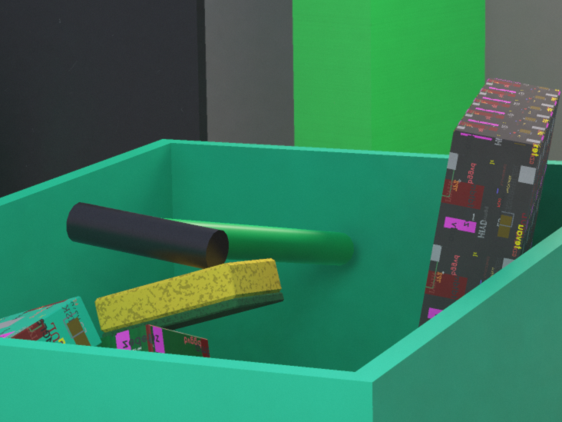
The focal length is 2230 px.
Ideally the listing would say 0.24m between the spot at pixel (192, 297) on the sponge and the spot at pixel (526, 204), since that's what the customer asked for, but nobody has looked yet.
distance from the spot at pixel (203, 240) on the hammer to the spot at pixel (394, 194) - 0.29m
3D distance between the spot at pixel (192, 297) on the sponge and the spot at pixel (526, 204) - 0.21m
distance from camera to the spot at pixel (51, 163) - 1.81m
